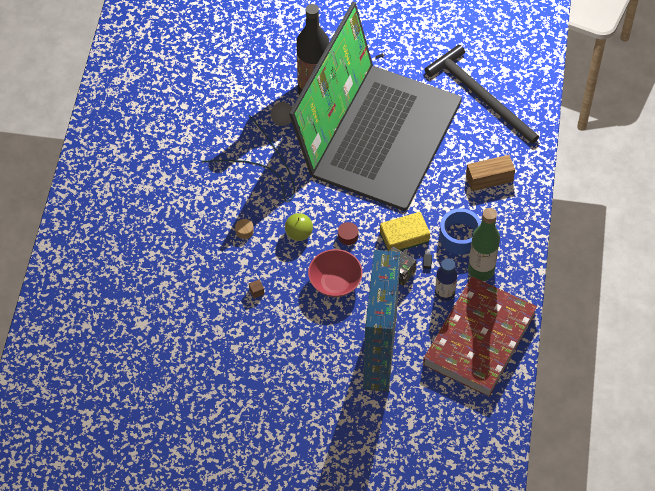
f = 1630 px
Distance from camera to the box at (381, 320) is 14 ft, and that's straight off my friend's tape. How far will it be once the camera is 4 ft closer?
10 ft
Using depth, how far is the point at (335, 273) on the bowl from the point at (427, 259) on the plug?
0.9 ft
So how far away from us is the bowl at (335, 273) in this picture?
15.6 ft
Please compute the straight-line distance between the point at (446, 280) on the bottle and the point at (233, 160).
2.6 ft
